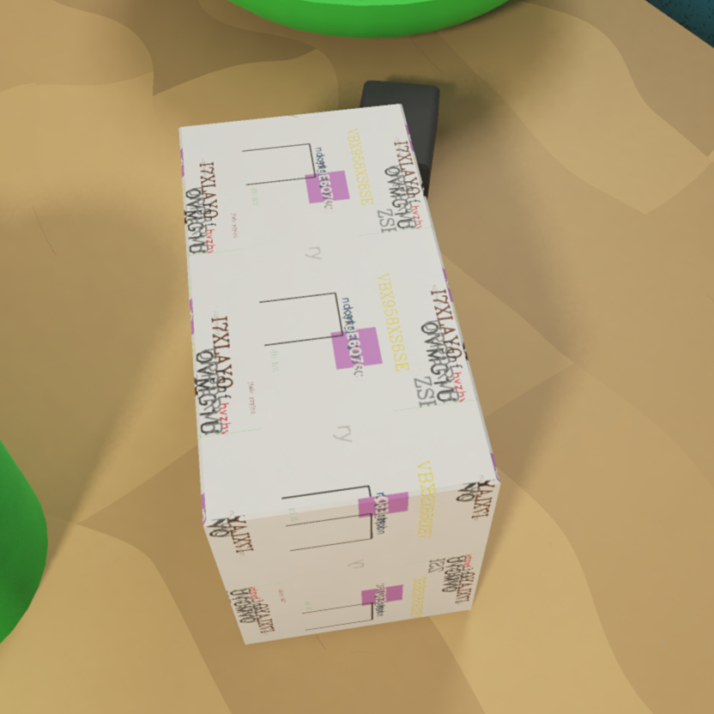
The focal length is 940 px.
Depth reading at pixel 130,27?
0.414 metres
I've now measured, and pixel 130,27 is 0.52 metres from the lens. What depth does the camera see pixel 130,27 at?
0.52 metres
